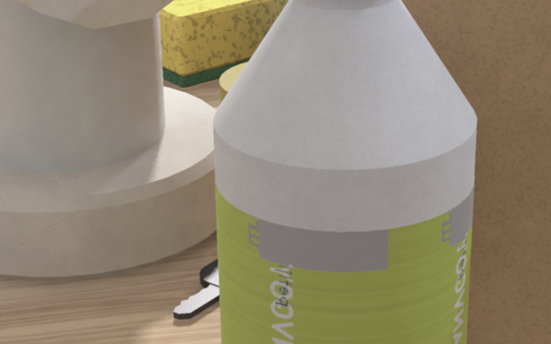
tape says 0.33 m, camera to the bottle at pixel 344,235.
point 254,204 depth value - 0.34 m
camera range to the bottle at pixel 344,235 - 0.33 m
